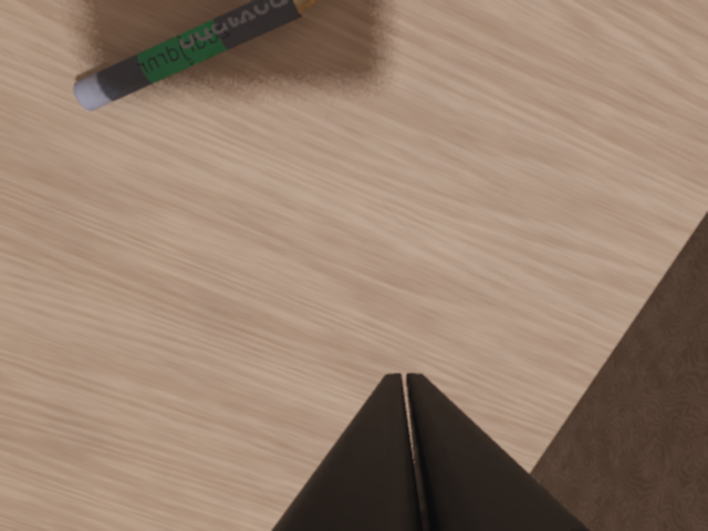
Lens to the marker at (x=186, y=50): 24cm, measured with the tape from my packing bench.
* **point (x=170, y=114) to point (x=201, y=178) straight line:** 3cm
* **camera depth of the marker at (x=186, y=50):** 24cm
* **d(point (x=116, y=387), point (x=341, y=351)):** 11cm
